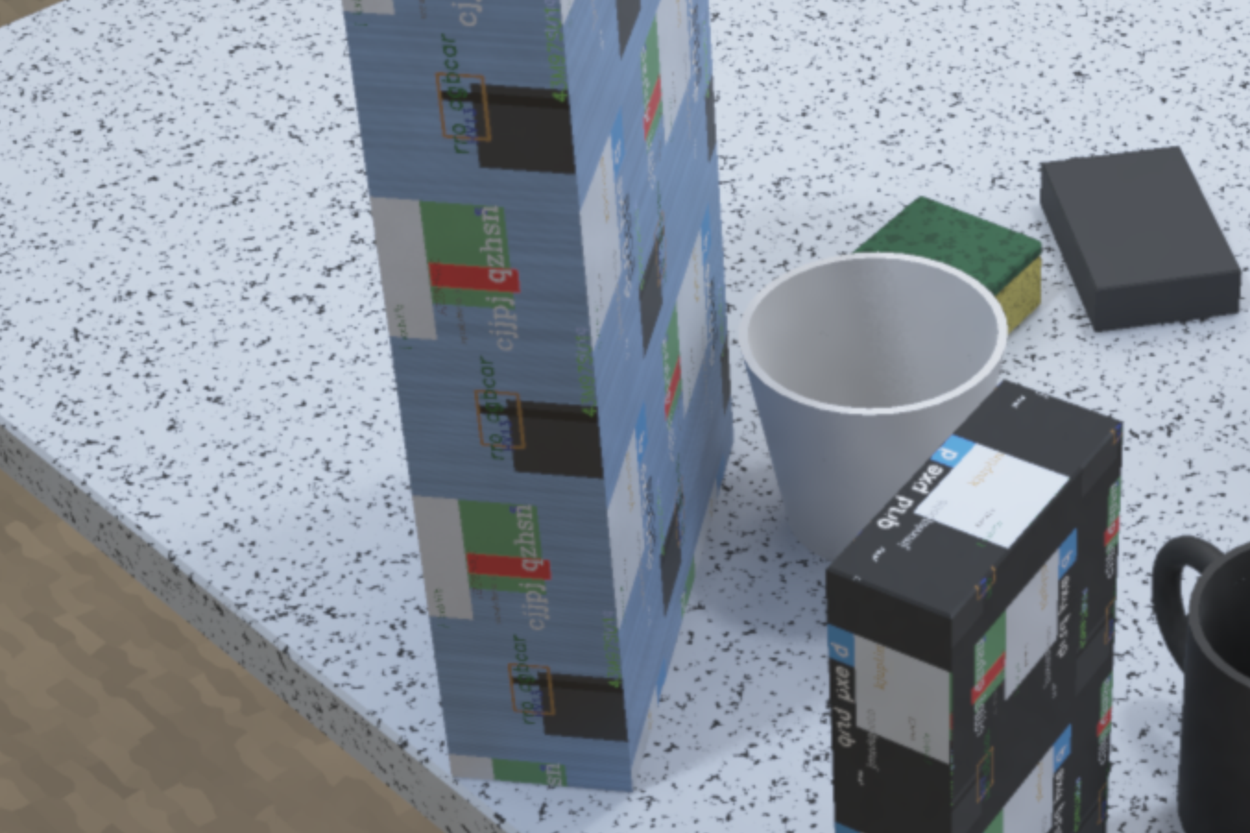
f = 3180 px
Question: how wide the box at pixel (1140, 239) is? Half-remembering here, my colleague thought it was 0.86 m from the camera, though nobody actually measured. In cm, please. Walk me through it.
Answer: Distance ≈ 121.3 cm
Edges: (1059, 248), (1218, 227)
Apparent size = √((1218 - 1059)² + (248 - 227)²) = 160 px
Physical size = distance × apparent size / focal length = 121.3 × 160 / 3180 = 6.1 cm
